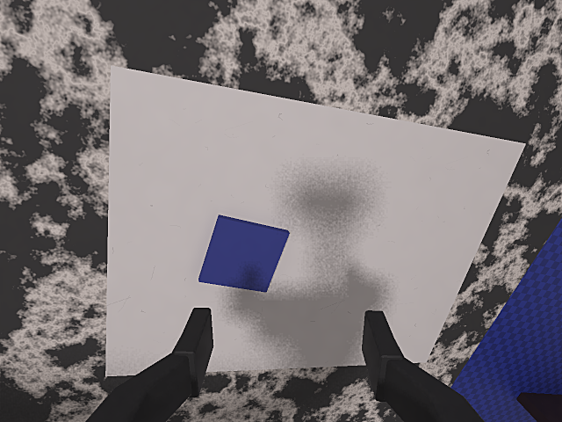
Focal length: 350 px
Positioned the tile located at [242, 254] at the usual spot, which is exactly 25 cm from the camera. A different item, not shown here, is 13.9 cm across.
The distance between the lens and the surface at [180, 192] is 22.6 cm.
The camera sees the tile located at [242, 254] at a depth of 25 cm.
